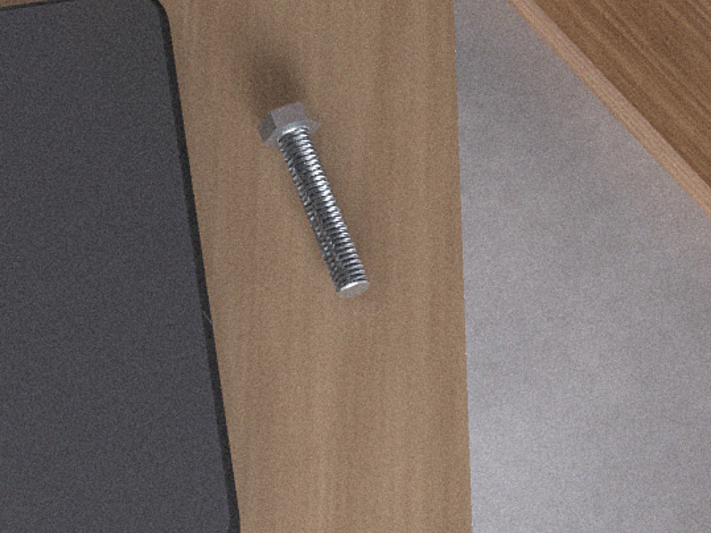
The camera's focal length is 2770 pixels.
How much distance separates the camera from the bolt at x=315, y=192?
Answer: ~633 millimeters
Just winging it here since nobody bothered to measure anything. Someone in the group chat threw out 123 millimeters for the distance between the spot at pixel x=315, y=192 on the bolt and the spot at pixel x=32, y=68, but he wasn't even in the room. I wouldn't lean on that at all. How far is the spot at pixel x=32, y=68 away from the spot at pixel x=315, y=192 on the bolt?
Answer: ~74 millimeters
